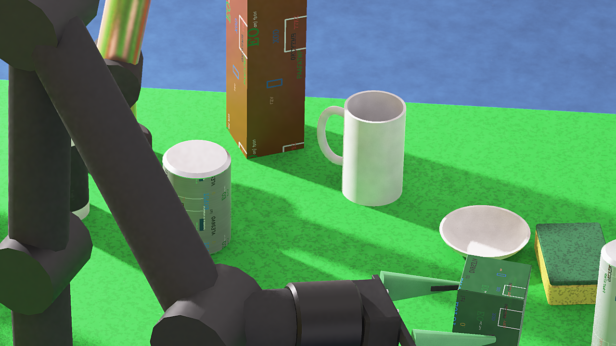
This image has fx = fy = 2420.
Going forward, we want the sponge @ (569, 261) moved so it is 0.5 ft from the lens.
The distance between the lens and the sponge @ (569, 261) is 8.5 ft.
